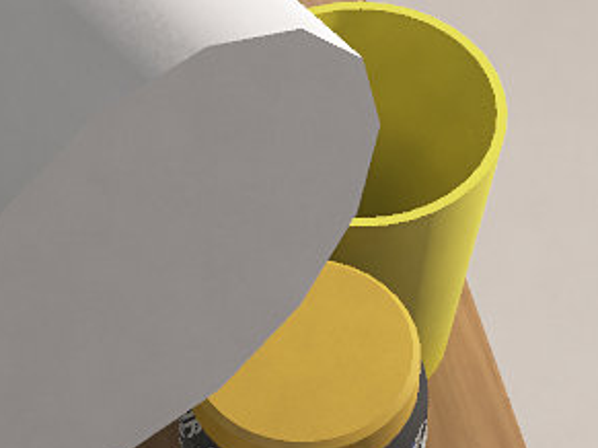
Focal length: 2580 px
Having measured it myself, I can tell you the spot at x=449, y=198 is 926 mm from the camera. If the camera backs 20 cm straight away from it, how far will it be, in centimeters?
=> 112.6 cm.
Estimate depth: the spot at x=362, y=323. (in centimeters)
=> 86.2 cm.
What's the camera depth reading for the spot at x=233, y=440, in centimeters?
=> 84.1 cm.
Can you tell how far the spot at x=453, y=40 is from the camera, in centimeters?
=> 97.4 cm.
